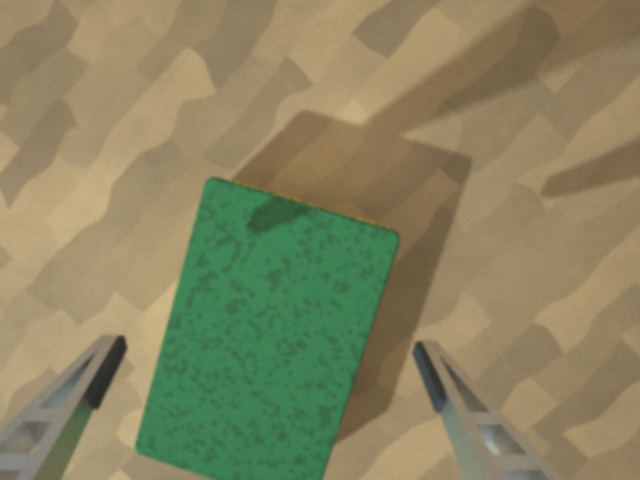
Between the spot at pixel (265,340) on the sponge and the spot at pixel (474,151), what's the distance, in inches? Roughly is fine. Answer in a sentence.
It comes to 4 in.
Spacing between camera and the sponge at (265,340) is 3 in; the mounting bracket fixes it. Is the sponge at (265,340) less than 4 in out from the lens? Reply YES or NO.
YES
